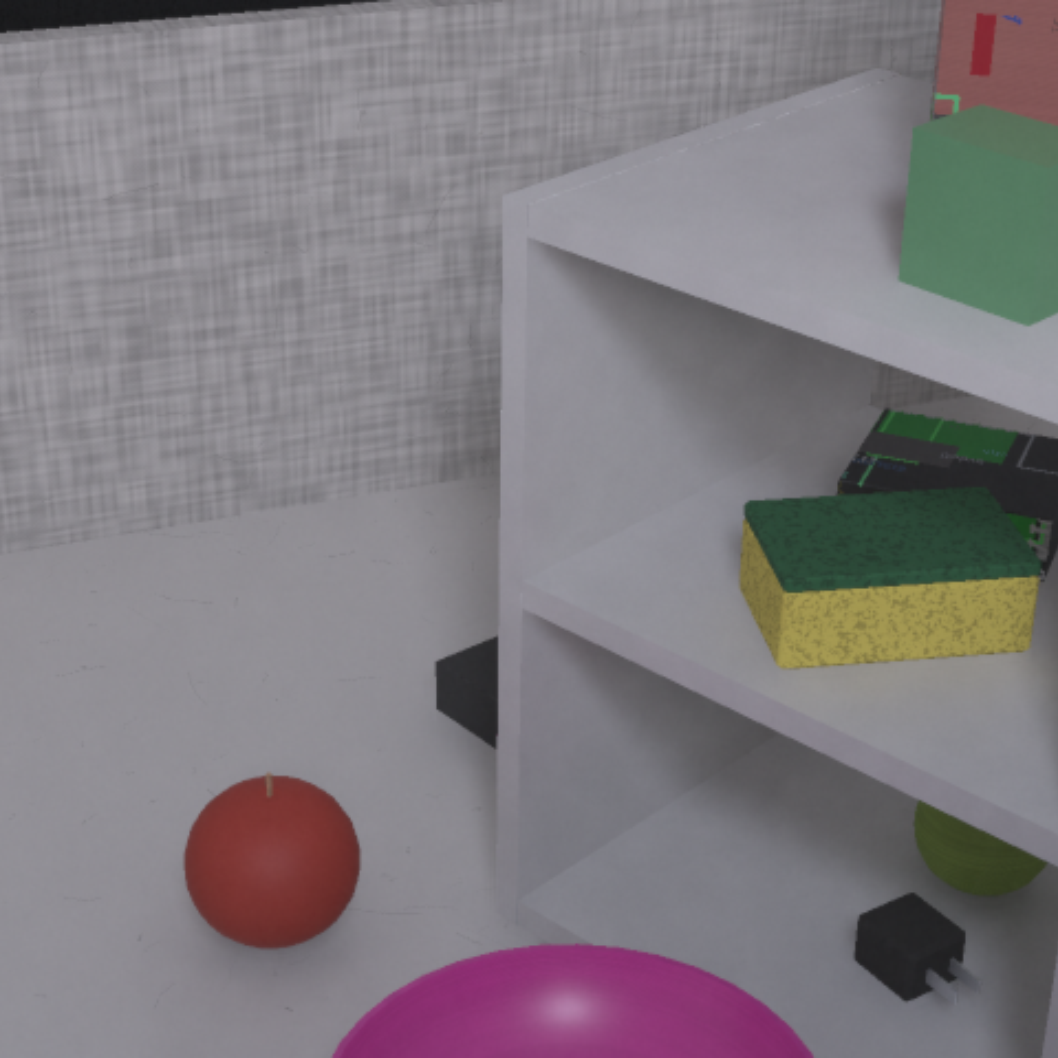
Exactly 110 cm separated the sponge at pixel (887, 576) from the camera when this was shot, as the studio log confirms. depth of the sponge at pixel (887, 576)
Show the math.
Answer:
Depth ≈ 110.0 cm (as stated)
So the depth is 110.0 cm.
